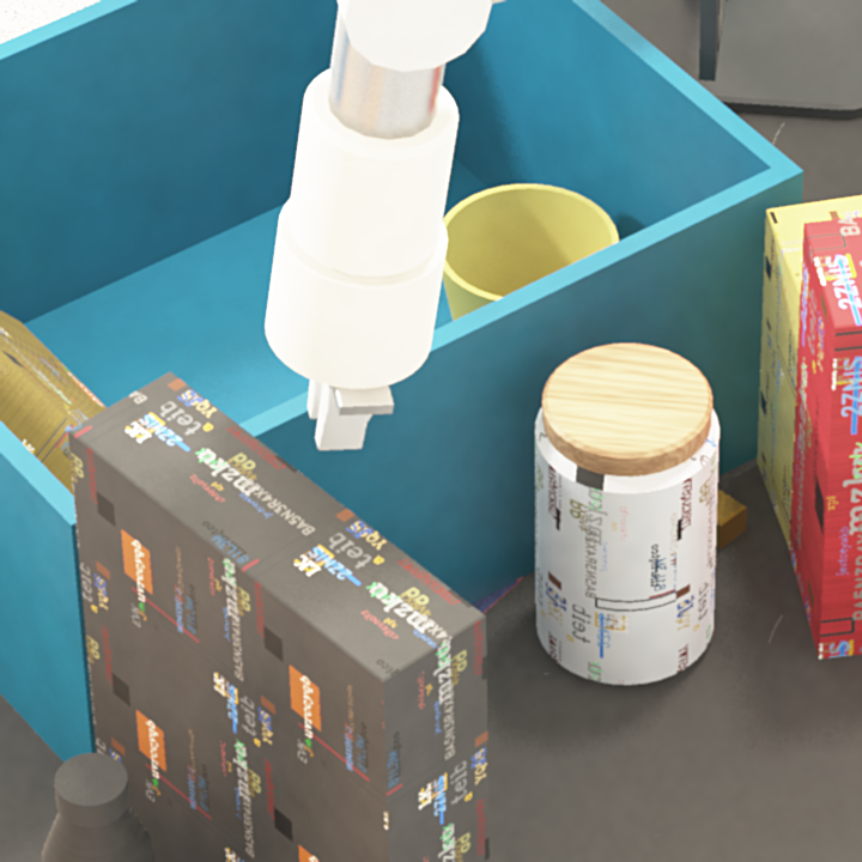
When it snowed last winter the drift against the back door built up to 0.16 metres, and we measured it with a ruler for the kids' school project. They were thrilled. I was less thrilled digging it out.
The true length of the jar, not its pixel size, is 0.16 metres.
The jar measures 0.08 metres across.
